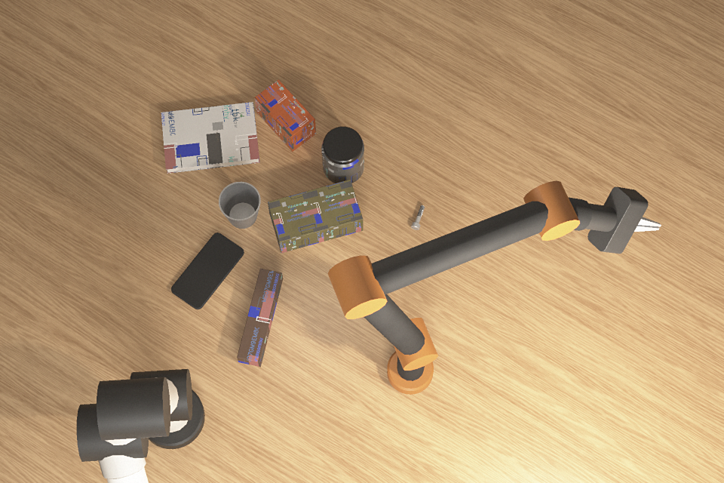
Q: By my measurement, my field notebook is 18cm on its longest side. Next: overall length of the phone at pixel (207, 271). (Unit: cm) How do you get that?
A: Distance from the camera ~ 285.6 cm
Opposite edges: (183, 301), (231, 240)
Span in pixels = sqrt((231 - 183)**2 + (301 - 240)**2) = 78 px
Focal length ~ 1380 px
Physical span = distance from the camera * span in pixels / focal length = 285.6 * 78 / 1380 = 16.1 cm
